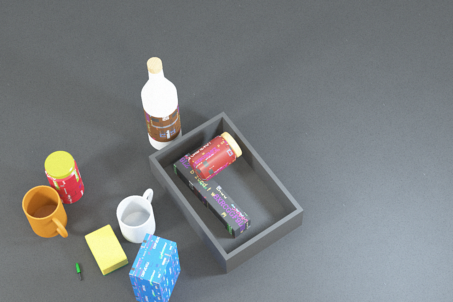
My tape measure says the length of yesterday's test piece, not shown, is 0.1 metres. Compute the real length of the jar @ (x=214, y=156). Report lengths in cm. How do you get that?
Depth ≈ 204.8 cm
Edges: (194, 171), (235, 141)
Span in the image = sqrt((235 - 194)^2 + (171 - 141)^2) = 51 px
Focal length ≈ 950 px
True span = depth * span in the image / focal length = 204.8 * 51 / 950 = 11.0 cm
